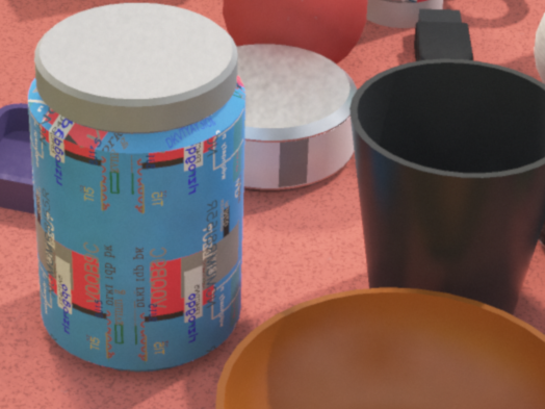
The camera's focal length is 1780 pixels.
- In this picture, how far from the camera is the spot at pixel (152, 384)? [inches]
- It's roughly 28.1 inches from the lens.
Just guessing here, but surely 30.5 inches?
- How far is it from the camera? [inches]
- 28.1 inches or so.
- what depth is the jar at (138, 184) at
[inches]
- It's about 26 inches away.
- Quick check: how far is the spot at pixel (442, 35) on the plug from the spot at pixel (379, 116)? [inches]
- 7.5 inches
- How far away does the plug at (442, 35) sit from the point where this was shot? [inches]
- Its depth is about 36.2 inches.
